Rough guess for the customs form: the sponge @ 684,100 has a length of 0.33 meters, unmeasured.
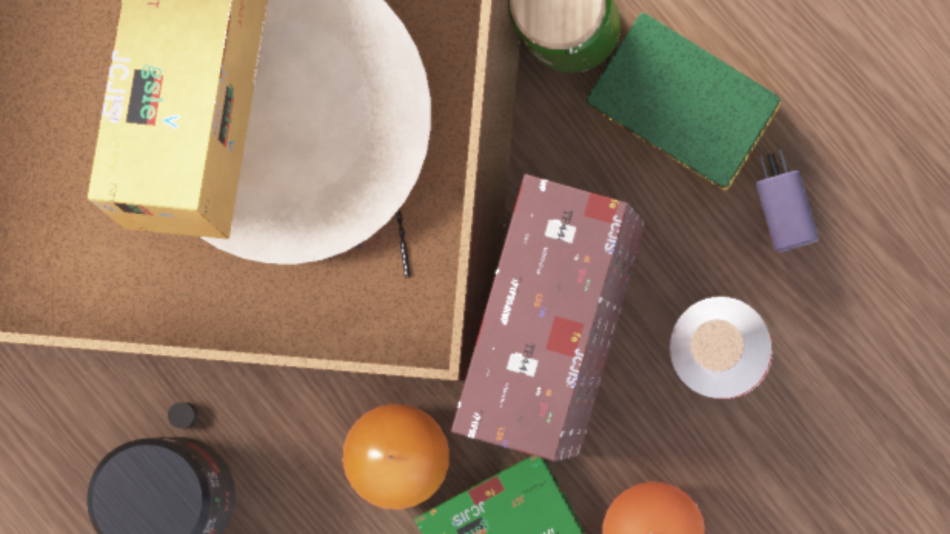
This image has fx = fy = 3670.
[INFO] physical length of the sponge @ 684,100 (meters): 0.1
